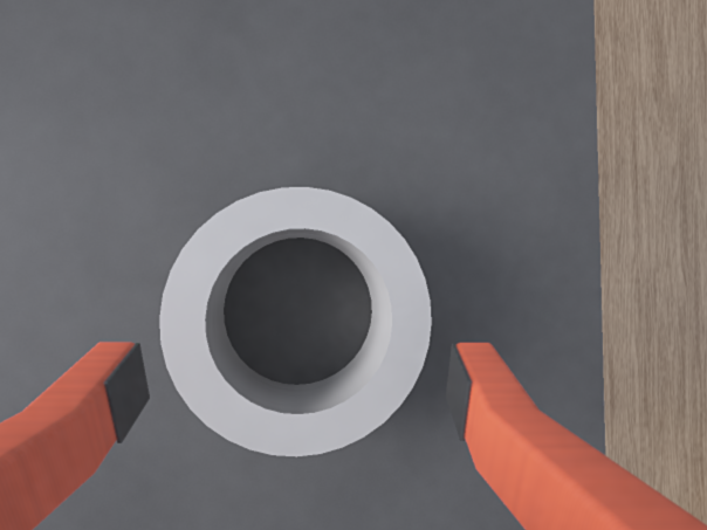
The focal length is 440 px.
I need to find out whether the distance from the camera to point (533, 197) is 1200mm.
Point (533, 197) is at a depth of 248mm.
